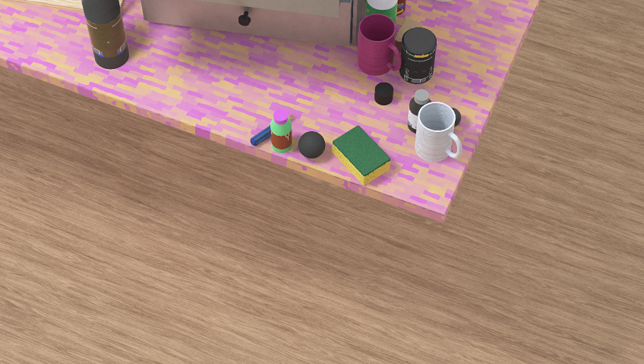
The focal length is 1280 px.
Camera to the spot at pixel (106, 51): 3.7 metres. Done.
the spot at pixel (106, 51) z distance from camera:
3.7 metres.
